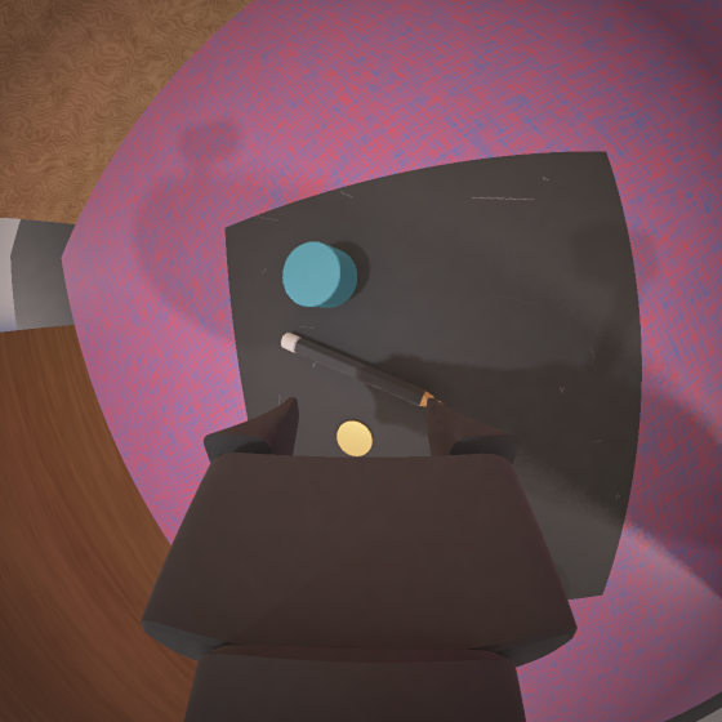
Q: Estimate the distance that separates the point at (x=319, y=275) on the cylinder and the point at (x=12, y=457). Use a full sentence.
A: A string stretched from the point at (x=319, y=275) on the cylinder to the point at (x=12, y=457) would measure 57 centimetres.
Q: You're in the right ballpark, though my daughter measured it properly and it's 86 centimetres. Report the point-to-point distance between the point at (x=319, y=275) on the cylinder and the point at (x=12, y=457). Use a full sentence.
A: The vector from the point at (x=319, y=275) on the cylinder to the point at (x=12, y=457) has a length of 86 centimetres.
